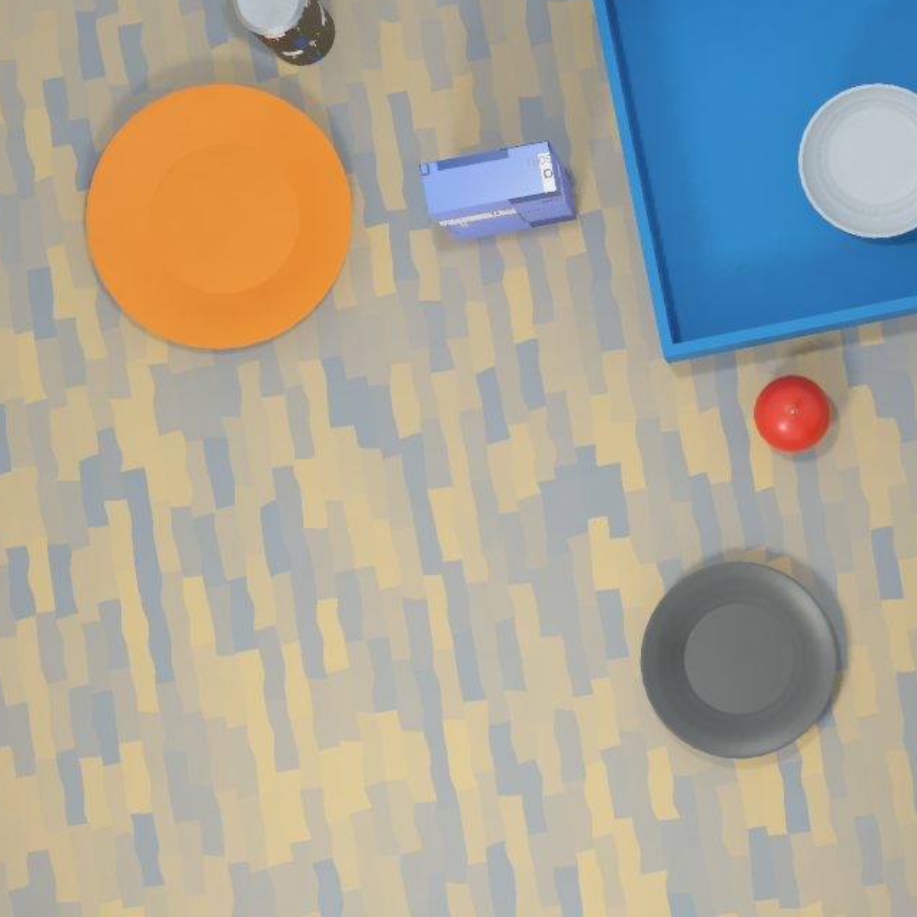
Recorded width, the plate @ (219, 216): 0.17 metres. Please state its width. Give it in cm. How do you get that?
True size ≈ 17.0 cm (as stated)
No estimate is needed, so the answer is 17.0 cm.
